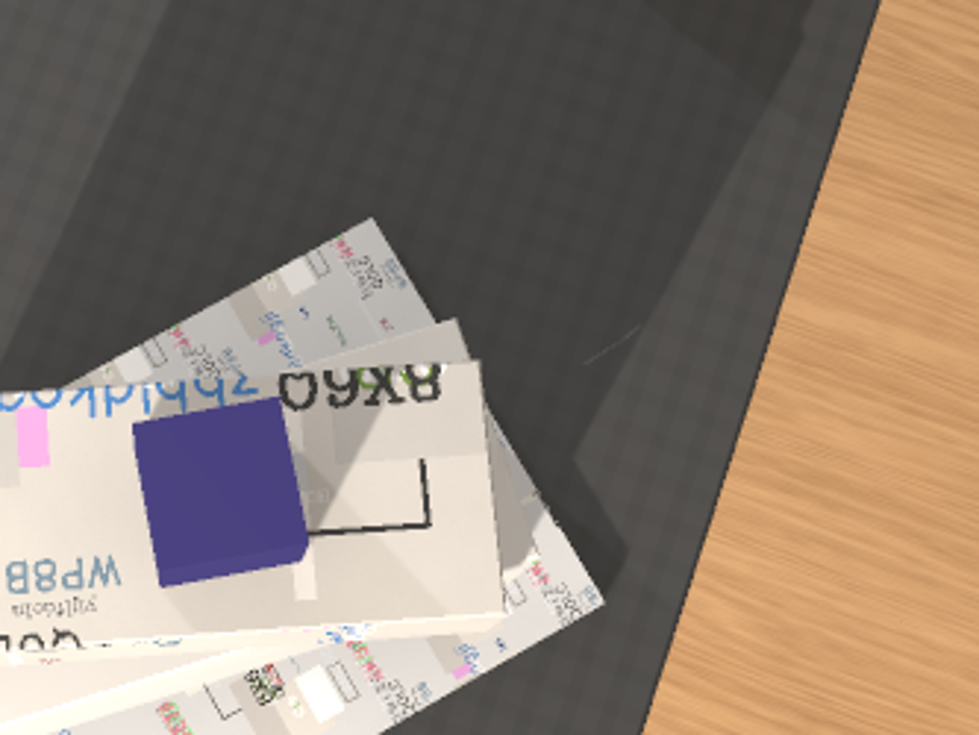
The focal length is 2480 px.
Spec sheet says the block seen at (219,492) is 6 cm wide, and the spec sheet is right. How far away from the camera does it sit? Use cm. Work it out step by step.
Physical size = 6.0 cm, as given
Edges: (144, 506), (295, 477)
Size in the image = √((295 − 144)² + (506 − 477)²) = 154 px
Distance from the camera = focal length × physical size ÷ size in the image = 2480 × 6.0 ÷ 154 = 96.6 cm
